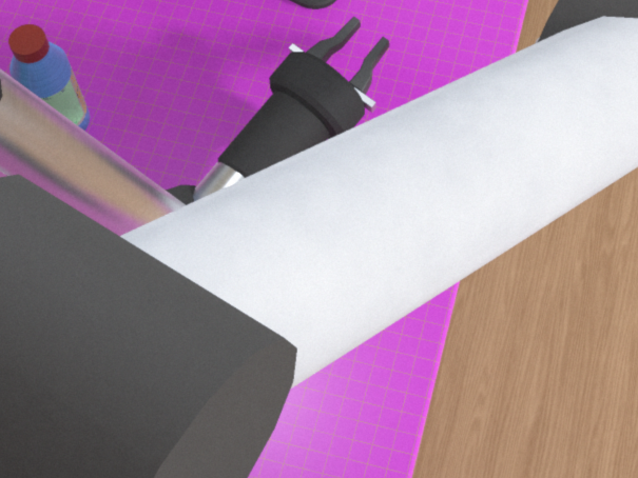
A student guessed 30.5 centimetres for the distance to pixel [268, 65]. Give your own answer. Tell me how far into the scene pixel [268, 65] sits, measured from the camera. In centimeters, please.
~114.5 centimetres
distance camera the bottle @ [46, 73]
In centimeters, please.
~103.2 centimetres
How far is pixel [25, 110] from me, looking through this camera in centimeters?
~80.4 centimetres
